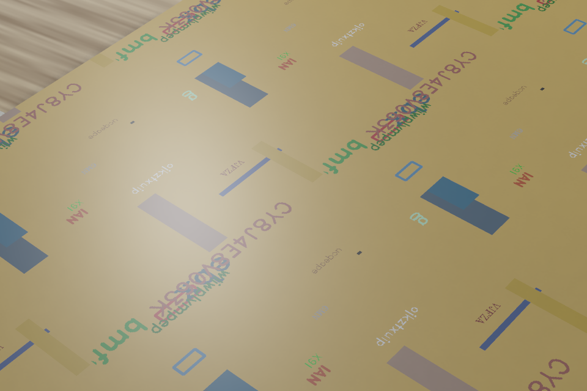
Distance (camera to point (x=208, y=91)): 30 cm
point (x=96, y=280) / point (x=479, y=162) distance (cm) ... 9.2
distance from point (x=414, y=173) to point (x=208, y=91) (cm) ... 6
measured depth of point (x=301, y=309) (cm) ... 24.5
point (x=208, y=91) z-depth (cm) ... 30
